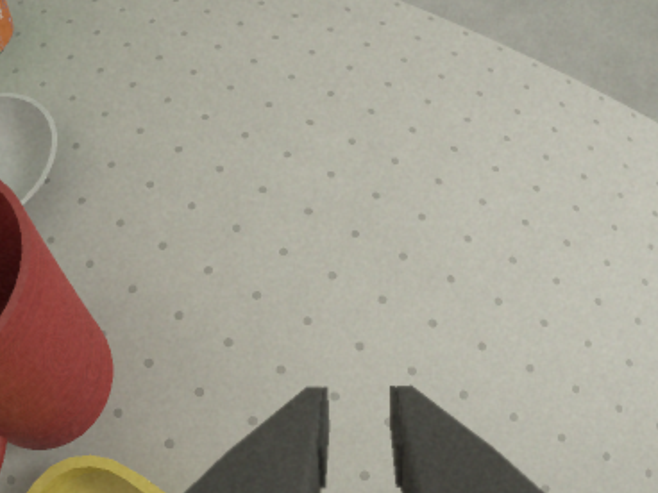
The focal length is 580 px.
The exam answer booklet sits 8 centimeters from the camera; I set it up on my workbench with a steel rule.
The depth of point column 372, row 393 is 26 centimeters.
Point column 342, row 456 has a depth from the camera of 25 centimeters.
